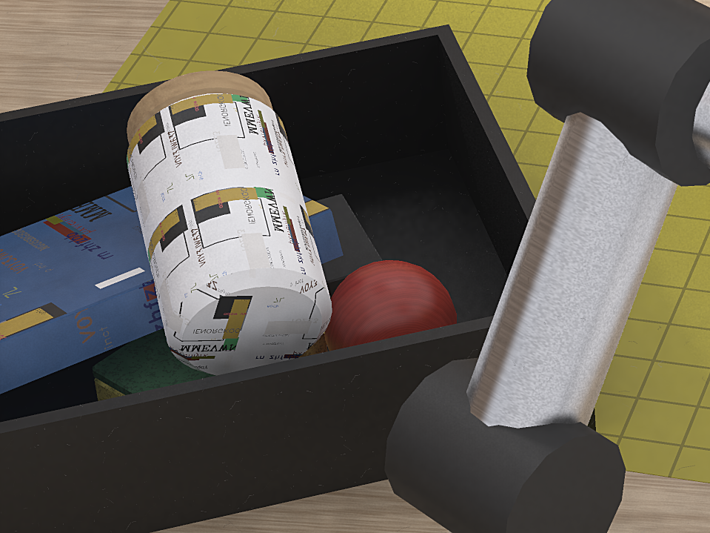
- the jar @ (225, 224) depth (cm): 143
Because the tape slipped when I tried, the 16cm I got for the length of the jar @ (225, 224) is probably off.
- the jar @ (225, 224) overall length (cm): 15
